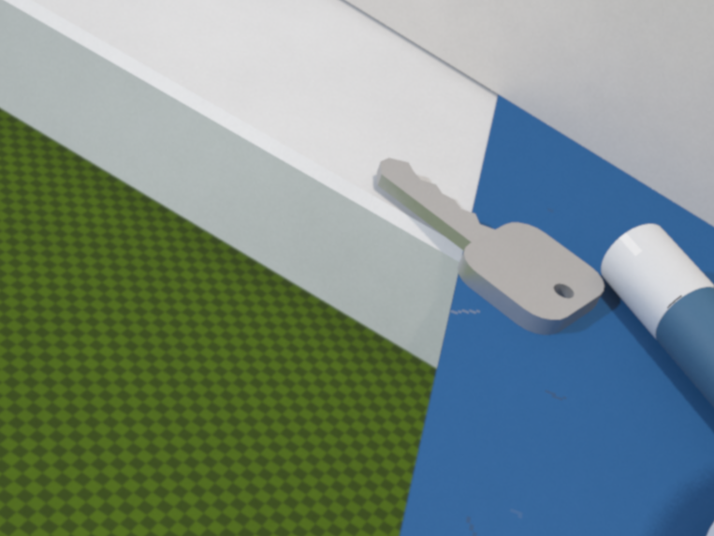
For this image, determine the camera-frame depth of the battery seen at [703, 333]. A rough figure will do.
about 23 cm

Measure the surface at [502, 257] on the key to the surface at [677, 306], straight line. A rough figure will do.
about 3 cm

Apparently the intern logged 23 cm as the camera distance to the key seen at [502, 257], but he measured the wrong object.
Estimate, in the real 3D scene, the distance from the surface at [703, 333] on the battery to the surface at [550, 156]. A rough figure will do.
about 7 cm

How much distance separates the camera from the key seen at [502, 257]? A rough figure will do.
about 25 cm

